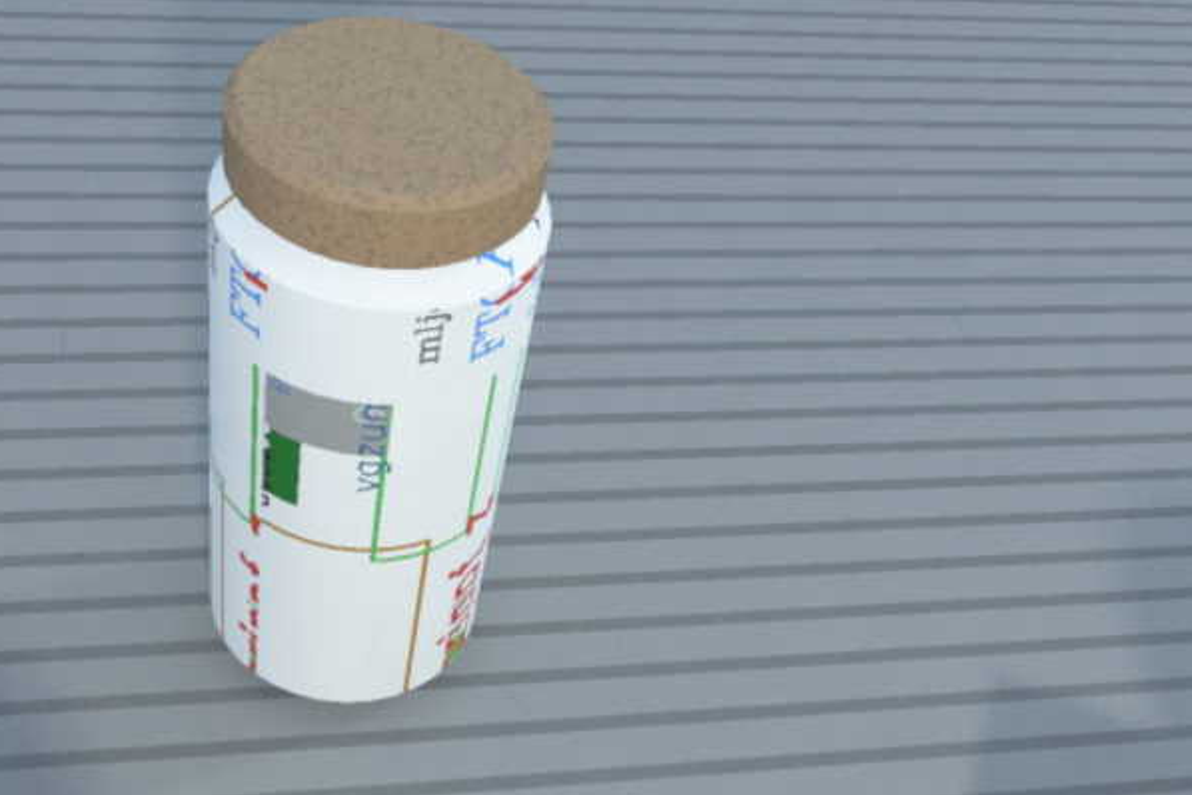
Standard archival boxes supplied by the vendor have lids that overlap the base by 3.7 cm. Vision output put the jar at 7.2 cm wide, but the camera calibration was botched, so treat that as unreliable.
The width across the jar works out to 5.7 cm.
